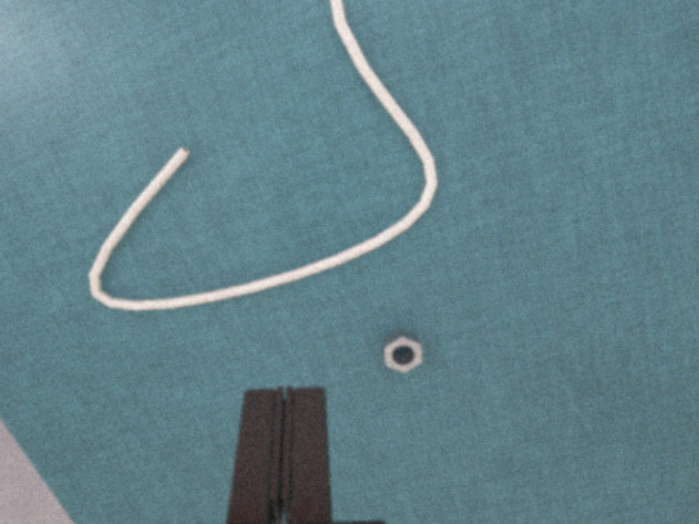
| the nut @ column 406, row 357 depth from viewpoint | 23.5 centimetres |
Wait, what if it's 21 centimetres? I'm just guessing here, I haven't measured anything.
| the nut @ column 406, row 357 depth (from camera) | 23.5 centimetres |
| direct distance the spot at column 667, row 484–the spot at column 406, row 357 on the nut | 18.5 centimetres |
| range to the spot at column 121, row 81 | 18.1 centimetres |
